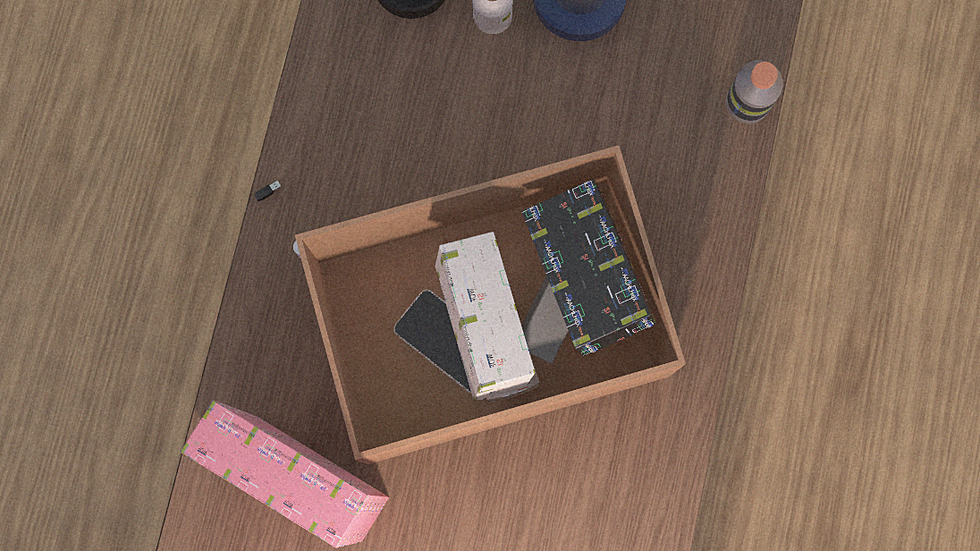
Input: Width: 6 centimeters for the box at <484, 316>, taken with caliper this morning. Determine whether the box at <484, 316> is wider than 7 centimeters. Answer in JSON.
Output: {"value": false}
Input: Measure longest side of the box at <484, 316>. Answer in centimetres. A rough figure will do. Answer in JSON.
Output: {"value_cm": 15}
